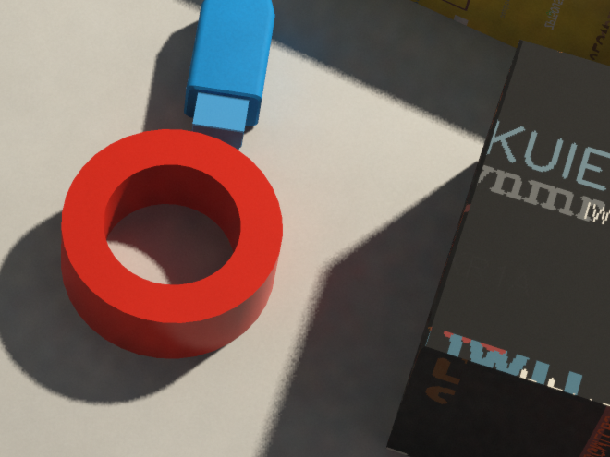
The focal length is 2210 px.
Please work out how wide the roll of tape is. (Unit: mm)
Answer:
51
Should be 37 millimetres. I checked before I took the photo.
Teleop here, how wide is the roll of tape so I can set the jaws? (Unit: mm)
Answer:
37
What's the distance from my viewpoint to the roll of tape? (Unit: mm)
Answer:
385
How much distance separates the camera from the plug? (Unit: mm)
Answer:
394
